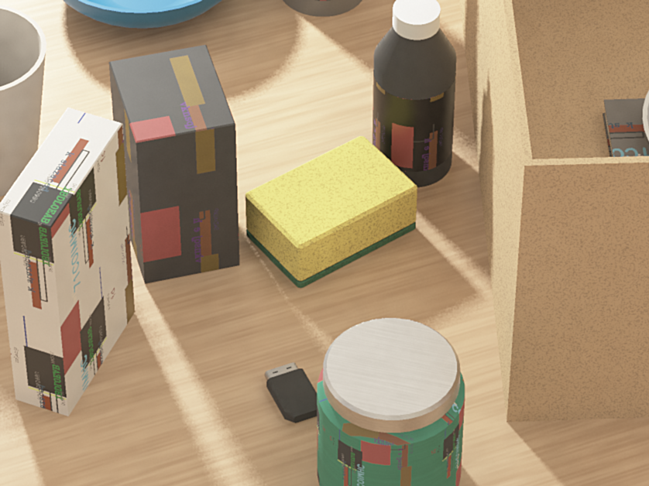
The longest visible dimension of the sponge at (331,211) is 0.1 m.
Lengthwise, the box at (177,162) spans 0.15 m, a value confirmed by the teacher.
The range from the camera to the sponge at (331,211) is 1.96 m.
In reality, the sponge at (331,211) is 0.07 m wide.
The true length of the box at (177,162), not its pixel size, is 0.15 m.
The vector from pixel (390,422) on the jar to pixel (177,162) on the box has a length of 0.25 m.
